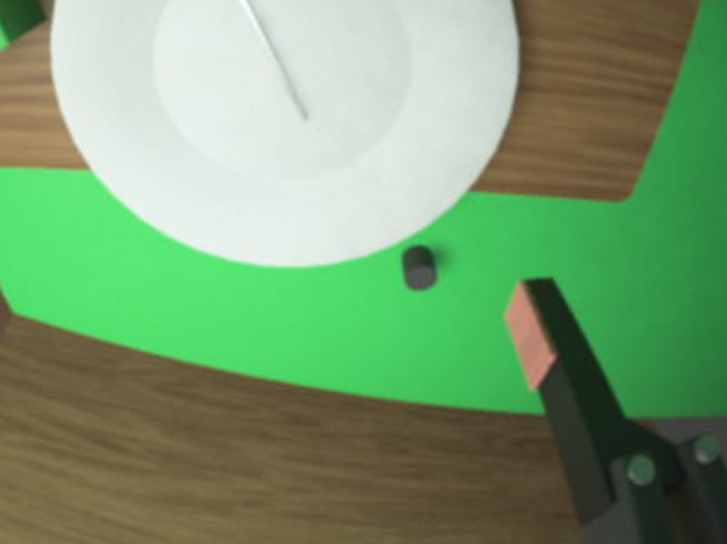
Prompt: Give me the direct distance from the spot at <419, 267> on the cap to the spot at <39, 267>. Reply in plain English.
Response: Straight-line distance, the spot at <419, 267> on the cap to the spot at <39, 267>: 10 inches.

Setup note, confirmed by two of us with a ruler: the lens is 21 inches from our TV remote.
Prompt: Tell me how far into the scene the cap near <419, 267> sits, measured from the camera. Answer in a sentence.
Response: The camera is separated from the cap near <419, 267> by 11 inches.

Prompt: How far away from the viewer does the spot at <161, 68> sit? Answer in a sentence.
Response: The z-distance from the camera to the spot at <161, 68> is 8 inches.

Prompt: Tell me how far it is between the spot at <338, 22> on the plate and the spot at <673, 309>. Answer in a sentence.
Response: The distance from the spot at <338, 22> on the plate to the spot at <673, 309> is 14 inches.

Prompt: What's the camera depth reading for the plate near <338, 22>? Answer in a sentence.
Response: Measured from the camera, the plate near <338, 22> is 8 inches away.

